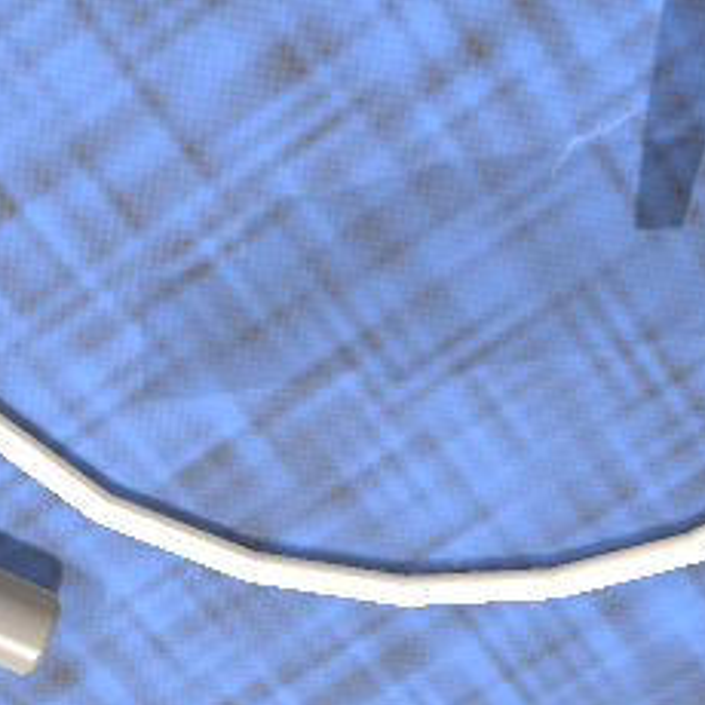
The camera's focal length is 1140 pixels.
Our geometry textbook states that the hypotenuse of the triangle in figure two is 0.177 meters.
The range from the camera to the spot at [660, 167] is 0.17 meters.
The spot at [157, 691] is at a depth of 0.194 meters.
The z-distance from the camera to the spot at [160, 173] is 0.16 meters.
